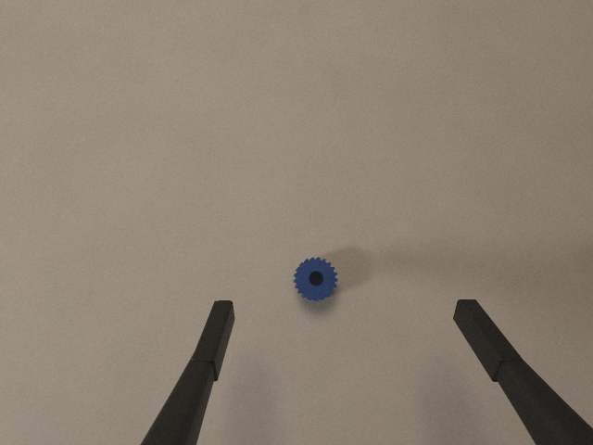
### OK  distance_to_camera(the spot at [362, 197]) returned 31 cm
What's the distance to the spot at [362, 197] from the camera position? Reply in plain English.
Seen from the camera, the spot at [362, 197] lies at a depth of 31 cm.

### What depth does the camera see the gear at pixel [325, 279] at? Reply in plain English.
The range from the camera to the gear at pixel [325, 279] is 26.7 cm.

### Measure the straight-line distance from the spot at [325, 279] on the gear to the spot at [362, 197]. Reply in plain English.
The vector from the spot at [325, 279] on the gear to the spot at [362, 197] has a length of 9.5 cm.

